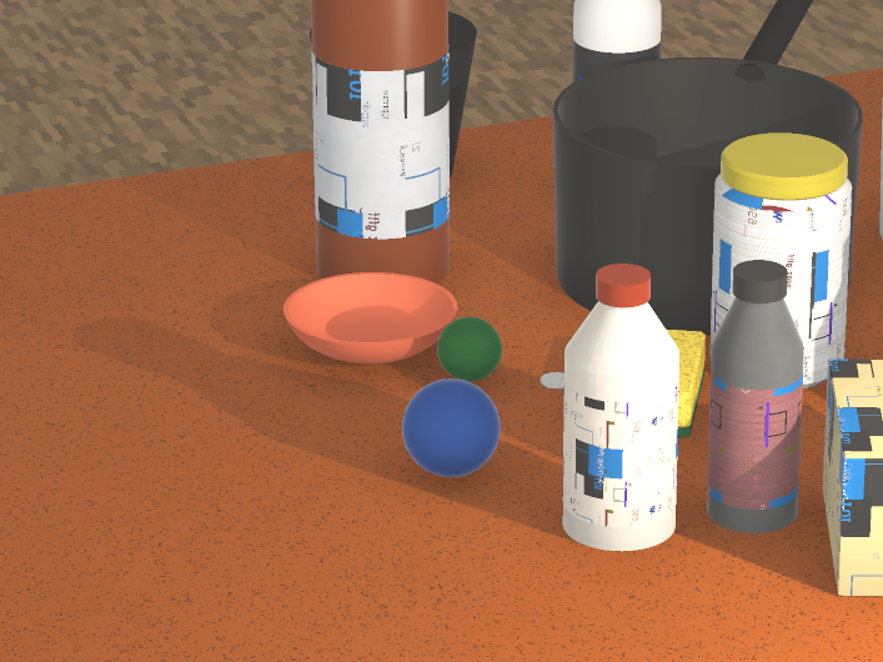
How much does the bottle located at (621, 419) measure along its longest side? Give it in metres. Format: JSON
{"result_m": 0.16}

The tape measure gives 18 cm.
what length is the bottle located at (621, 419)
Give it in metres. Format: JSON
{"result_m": 0.18}

